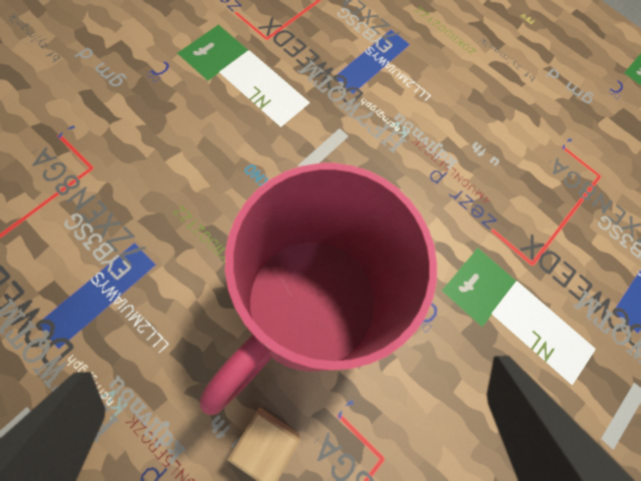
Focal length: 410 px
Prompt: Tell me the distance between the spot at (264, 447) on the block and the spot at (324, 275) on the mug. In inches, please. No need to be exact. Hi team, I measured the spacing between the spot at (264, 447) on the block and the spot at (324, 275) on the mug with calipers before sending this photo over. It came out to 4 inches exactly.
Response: 4 inches

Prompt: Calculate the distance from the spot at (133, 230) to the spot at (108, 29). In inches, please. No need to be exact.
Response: 6 inches

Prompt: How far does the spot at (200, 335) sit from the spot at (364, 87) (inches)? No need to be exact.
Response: 8 inches

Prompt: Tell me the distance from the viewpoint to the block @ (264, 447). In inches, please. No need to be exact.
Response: 8 inches

